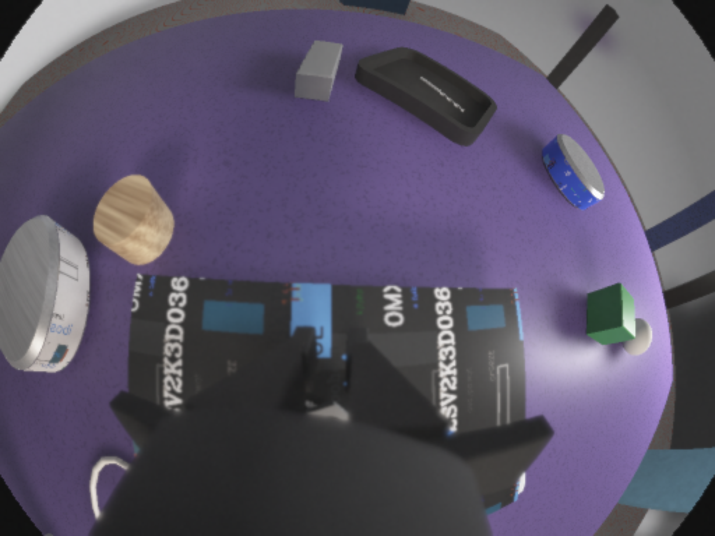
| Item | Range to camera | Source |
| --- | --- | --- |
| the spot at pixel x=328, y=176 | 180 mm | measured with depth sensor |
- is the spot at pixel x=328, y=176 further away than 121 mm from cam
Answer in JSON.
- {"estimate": true}
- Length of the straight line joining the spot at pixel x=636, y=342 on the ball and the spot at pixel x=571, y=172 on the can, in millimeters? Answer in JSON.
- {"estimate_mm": 240}
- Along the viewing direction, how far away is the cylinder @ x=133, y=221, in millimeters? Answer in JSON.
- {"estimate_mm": 103}
